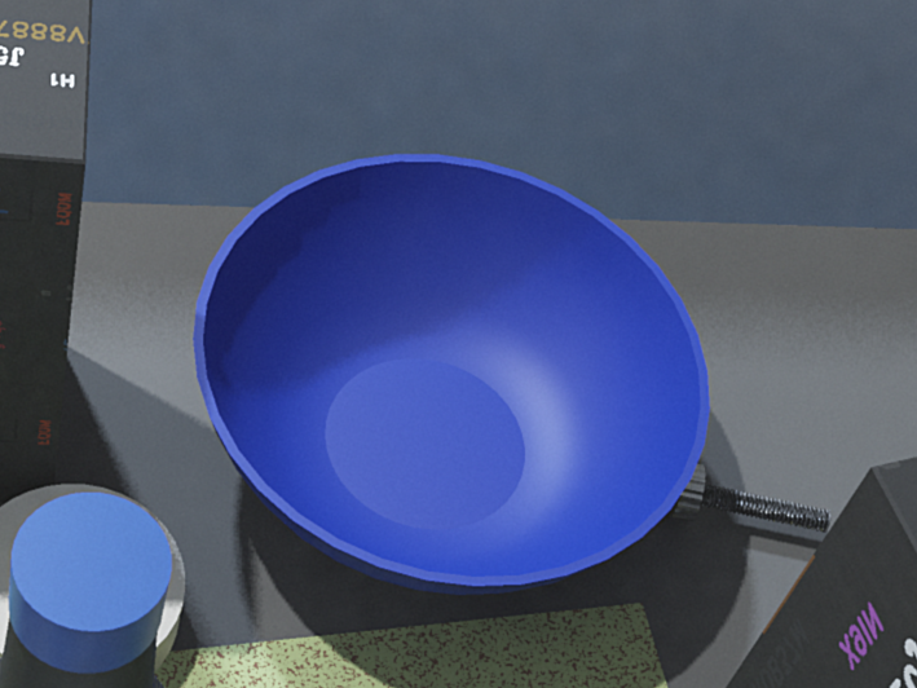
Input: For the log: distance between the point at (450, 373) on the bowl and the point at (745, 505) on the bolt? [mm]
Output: Approx. 108 millimetres
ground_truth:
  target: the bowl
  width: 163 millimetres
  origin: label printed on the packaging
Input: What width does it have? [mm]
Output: 163 millimetres
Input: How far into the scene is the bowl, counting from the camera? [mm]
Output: Approx. 738 millimetres
